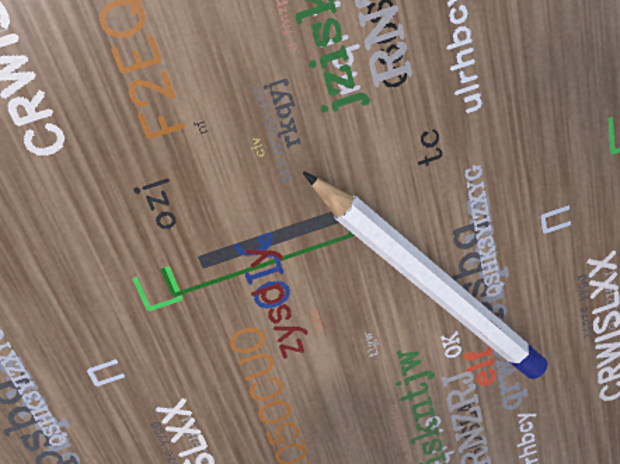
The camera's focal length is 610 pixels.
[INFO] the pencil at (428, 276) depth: 19.4 centimeters
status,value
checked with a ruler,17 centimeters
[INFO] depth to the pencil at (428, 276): 17 centimeters
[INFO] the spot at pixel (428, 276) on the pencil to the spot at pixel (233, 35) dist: 8.2 centimeters
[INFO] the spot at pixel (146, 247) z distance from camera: 16 centimeters
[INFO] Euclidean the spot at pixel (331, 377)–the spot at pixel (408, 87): 8.9 centimeters
